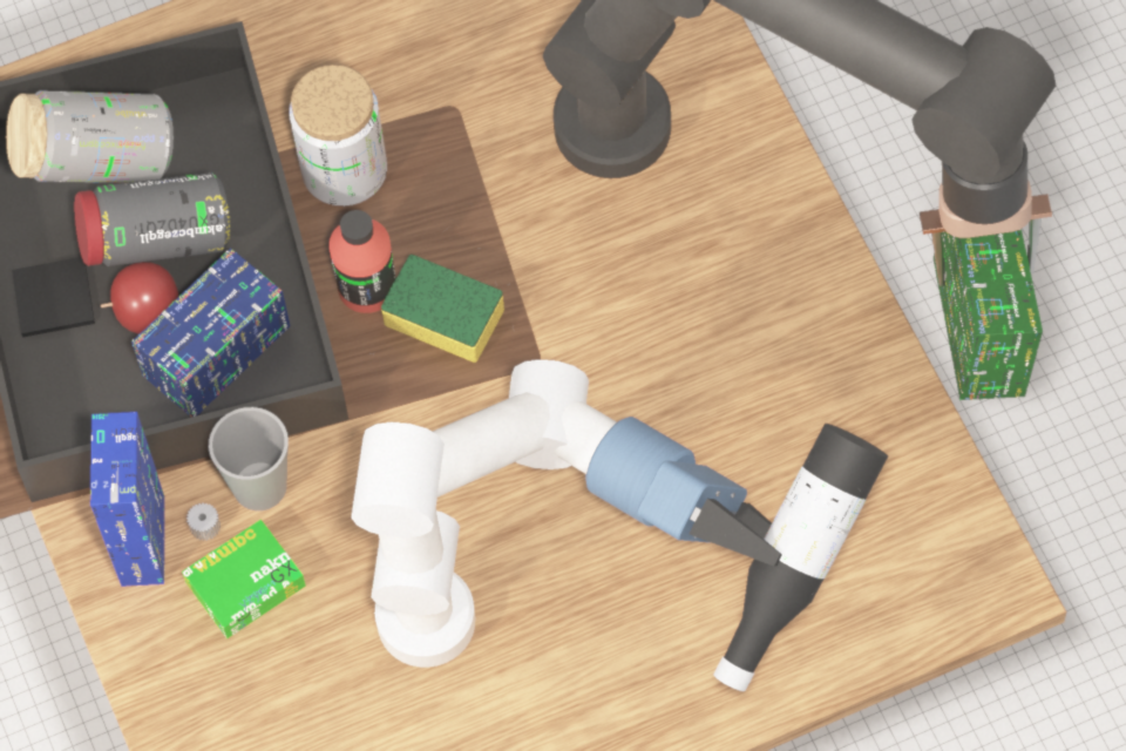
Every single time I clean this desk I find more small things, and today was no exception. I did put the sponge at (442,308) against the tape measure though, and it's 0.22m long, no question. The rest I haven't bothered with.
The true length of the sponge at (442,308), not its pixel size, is 0.22m.
